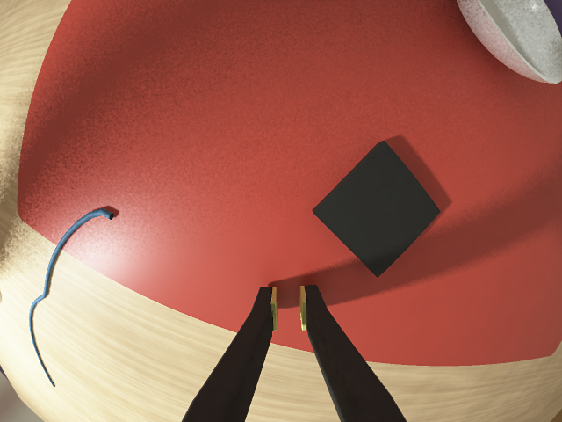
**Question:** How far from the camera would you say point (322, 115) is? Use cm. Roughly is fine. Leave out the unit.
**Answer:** 12

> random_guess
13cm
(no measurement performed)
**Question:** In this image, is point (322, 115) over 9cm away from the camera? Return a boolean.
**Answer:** true

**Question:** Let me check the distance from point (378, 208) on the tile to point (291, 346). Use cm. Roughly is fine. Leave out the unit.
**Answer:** 10

